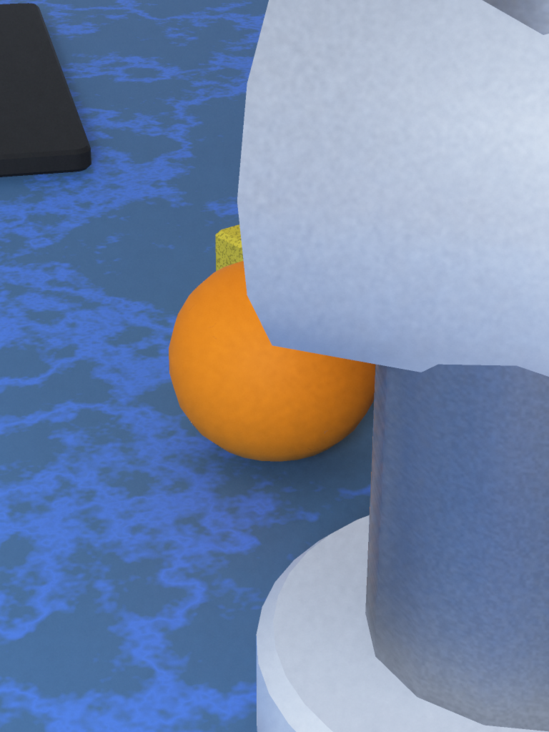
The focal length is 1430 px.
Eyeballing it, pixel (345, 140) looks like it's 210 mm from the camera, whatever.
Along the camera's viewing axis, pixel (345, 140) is 257 mm out.
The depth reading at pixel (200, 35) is 995 mm.
